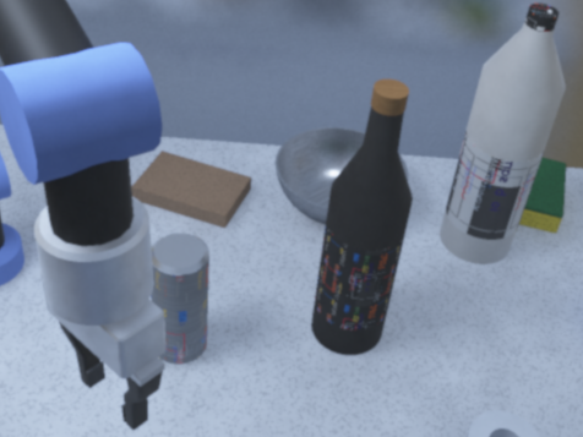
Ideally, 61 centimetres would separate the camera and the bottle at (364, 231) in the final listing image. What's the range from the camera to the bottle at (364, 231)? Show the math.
True size ≈ 7.2 cm
Edge pixels: (328, 210), (407, 223)
Apparent size = sqrt((407 - 328)^2 + (223 - 210)^2) = 80 px
Focal length ≈ 830 px
Depth = focal length * true size / apparent size = 830 * 7.2 / 80 = 74.7 cm
